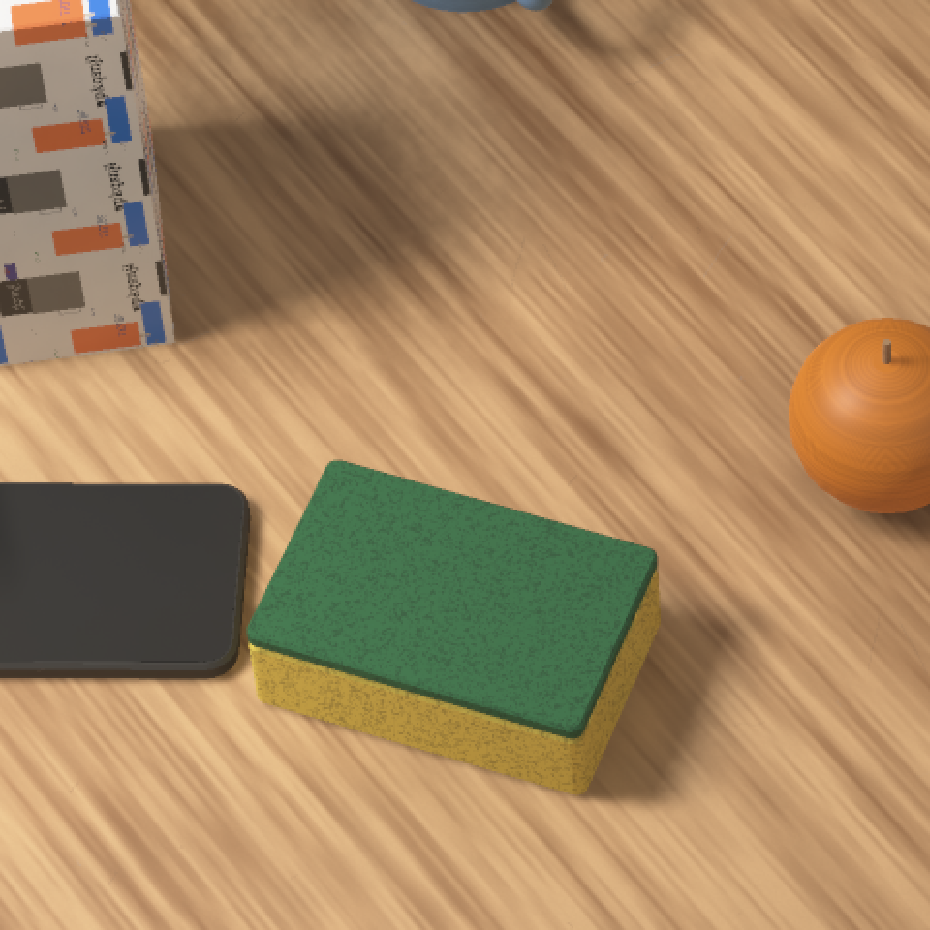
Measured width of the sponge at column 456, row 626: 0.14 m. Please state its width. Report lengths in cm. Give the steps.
Real size ≈ 14.0 cm (your figure)
There's nothing to calculate: the width is 14.0 cm.
